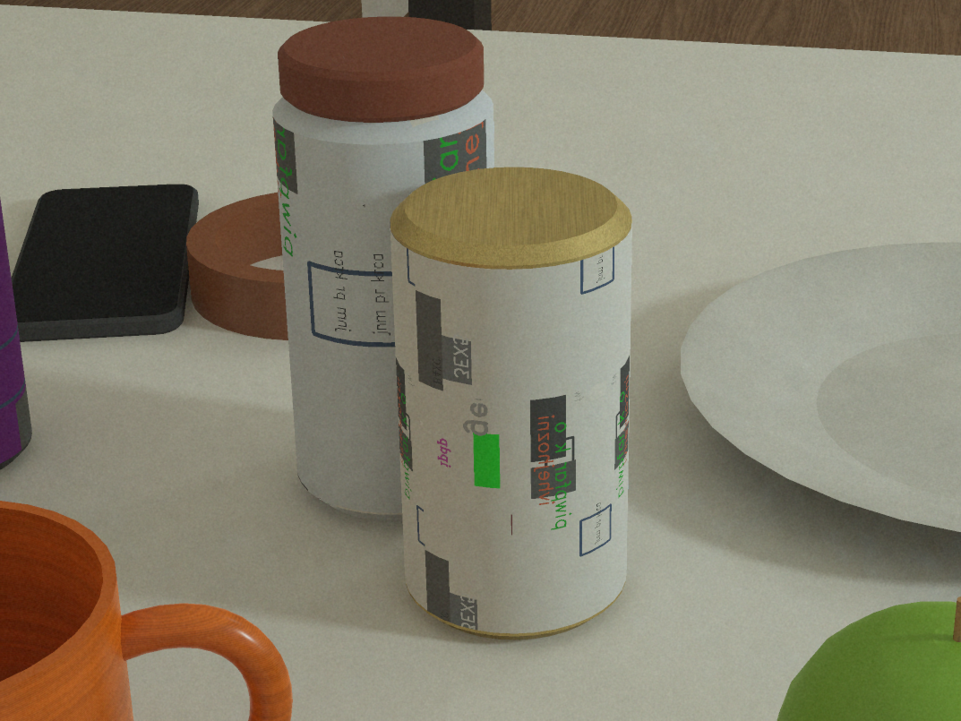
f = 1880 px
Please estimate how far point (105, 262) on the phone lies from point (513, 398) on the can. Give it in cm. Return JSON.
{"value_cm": 32}

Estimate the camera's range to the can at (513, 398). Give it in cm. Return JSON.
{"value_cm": 50}

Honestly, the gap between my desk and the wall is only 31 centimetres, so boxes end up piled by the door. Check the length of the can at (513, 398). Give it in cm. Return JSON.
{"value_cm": 13}

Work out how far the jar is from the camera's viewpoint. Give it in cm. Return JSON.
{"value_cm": 55}

